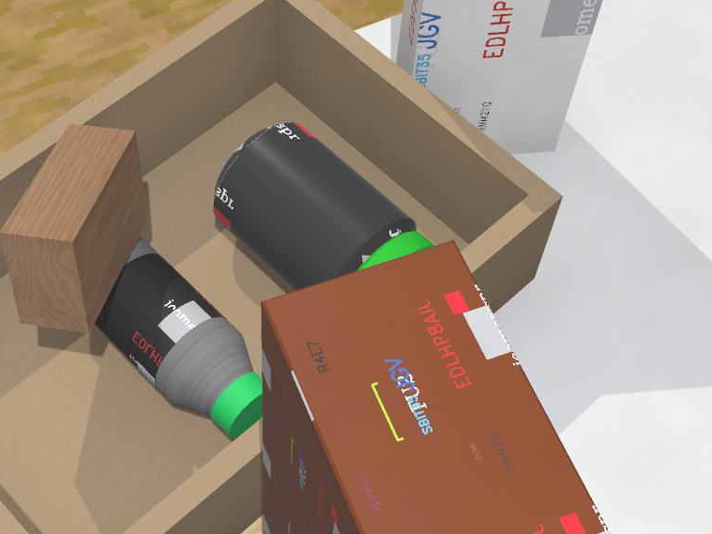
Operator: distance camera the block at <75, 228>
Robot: approx. 531 millimeters
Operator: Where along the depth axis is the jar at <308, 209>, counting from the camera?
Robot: approx. 605 millimeters
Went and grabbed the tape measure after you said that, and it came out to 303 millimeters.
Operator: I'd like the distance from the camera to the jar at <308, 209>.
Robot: 303 millimeters
